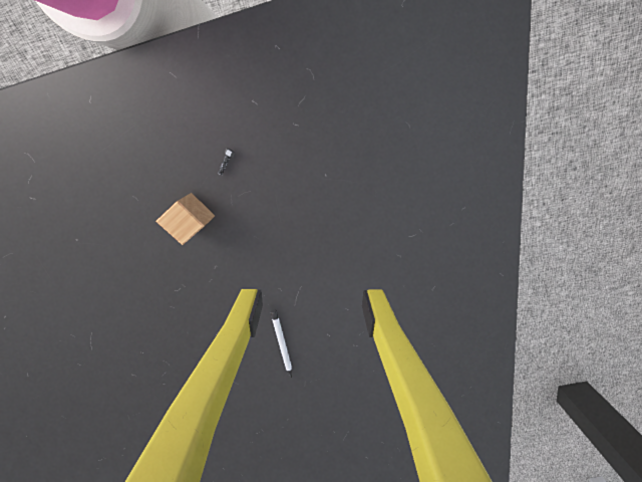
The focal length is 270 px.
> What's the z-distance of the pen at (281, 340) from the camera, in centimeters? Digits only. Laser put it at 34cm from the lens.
34
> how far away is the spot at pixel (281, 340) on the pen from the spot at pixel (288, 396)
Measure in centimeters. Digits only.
11
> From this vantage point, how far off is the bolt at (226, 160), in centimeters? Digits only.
25.3
